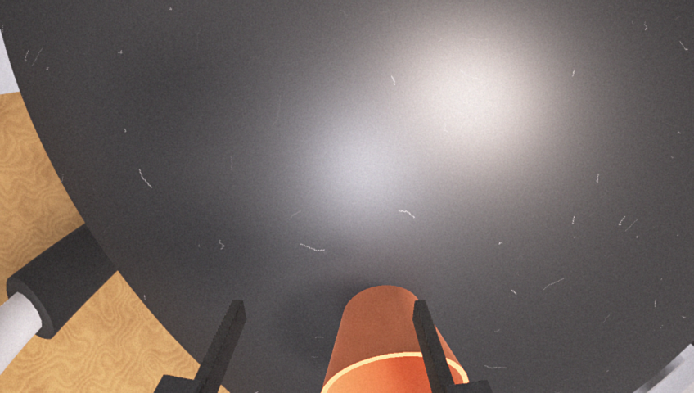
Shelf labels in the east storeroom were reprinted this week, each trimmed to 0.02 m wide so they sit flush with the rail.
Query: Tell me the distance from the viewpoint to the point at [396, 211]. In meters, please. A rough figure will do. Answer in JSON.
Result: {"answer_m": 0.22}
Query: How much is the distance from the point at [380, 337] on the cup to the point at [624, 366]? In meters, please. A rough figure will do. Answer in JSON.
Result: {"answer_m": 0.43}
